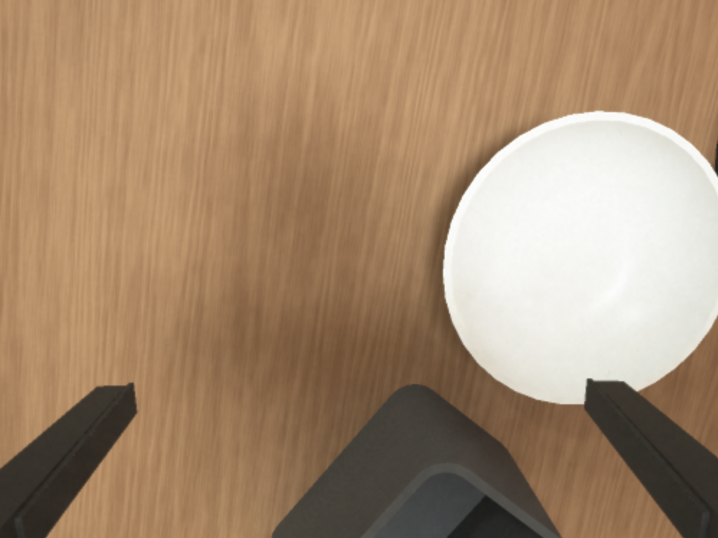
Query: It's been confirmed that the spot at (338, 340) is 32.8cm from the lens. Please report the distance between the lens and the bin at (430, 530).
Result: 35.3cm
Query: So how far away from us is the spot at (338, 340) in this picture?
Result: 32.8cm
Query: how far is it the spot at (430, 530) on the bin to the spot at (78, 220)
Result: 27cm
